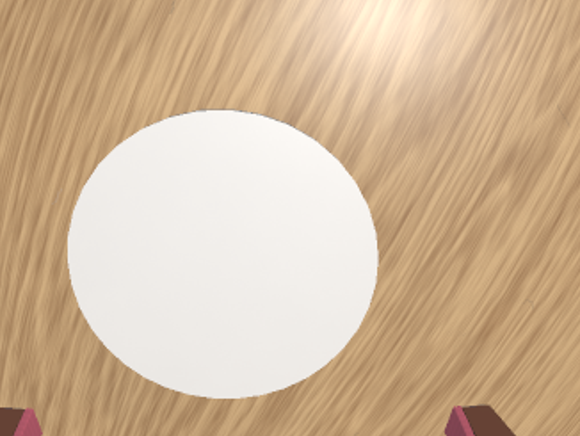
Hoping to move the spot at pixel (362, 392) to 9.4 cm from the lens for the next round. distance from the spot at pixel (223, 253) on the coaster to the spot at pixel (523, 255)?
The 3D distance between the spot at pixel (223, 253) on the coaster and the spot at pixel (523, 255) comes to 10 cm.
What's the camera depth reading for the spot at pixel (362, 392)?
Relative to the camera, the spot at pixel (362, 392) sits at a depth of 16.5 cm.
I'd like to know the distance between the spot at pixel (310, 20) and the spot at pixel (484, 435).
As the crow flies, the spot at pixel (310, 20) to the spot at pixel (484, 435) is 11.1 cm.
